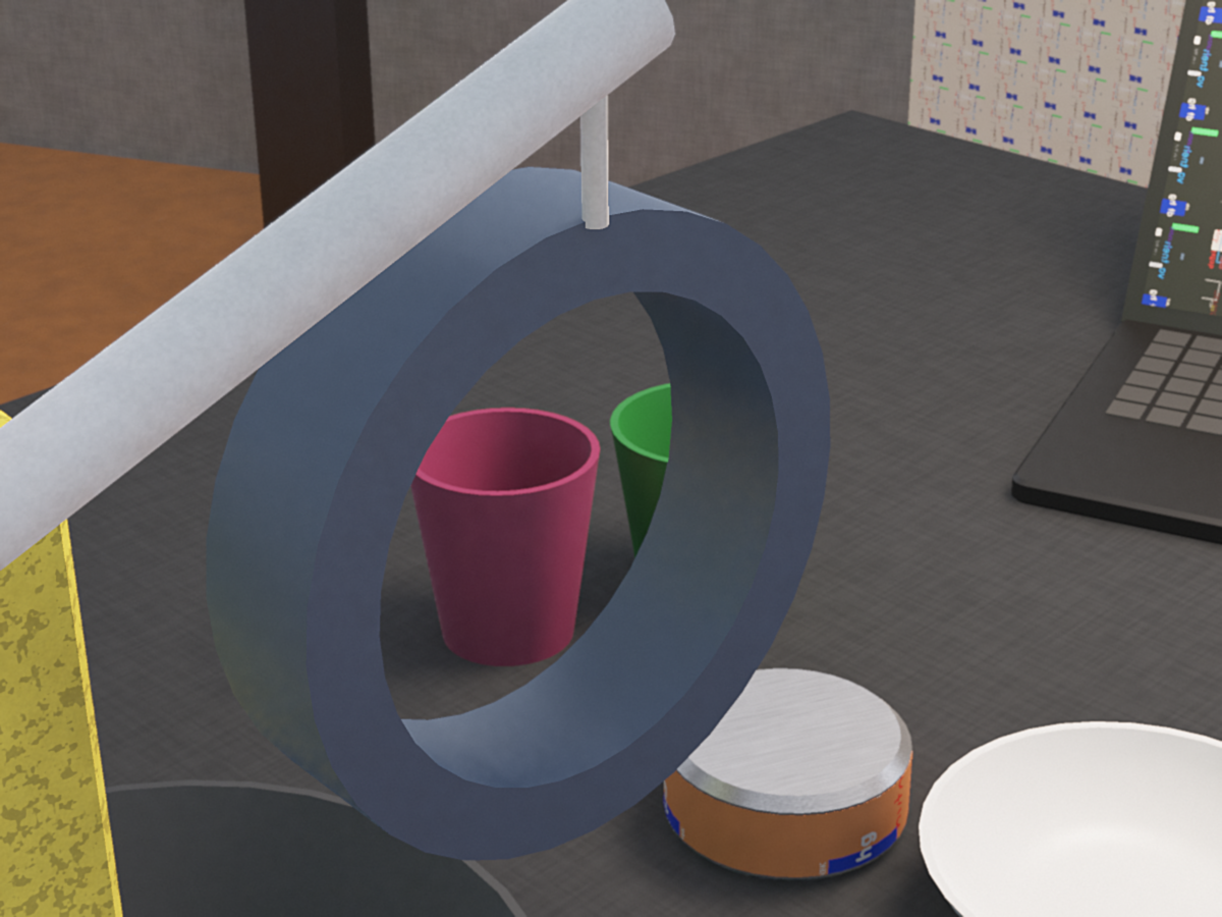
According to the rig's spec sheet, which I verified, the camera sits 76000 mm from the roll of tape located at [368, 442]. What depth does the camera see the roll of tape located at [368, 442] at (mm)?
76000 mm can't be right. It looks like about 265 mm.

